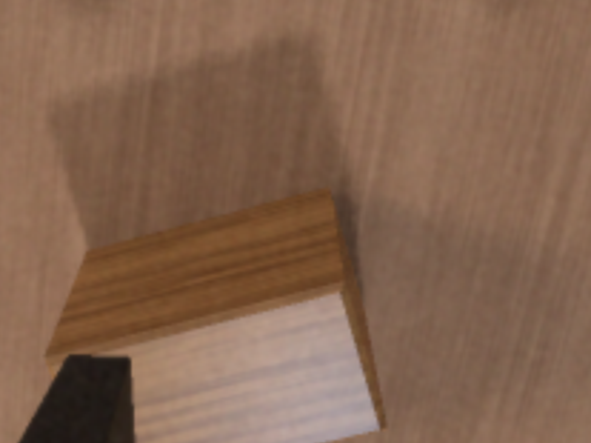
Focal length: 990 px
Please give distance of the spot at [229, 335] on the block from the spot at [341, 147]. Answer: About 50 millimetres apart.
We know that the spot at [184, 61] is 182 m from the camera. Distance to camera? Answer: 182 m can't be right. It looks like about 182 millimetres.
